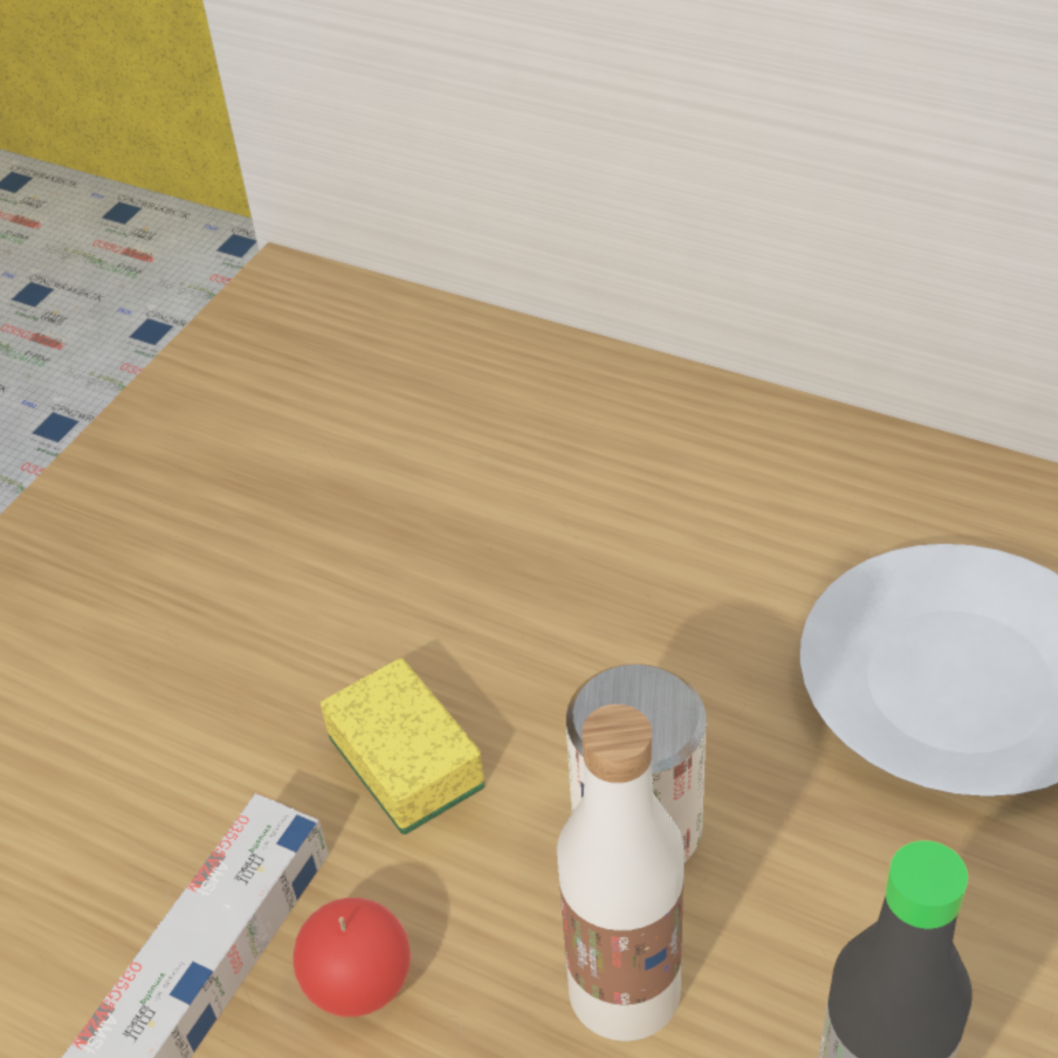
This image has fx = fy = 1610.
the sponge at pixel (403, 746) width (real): 63 mm
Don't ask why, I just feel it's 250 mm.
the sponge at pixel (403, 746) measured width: 63 mm
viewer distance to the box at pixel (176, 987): 841 mm
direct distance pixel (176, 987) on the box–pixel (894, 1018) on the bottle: 374 mm
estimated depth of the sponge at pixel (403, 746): 935 mm
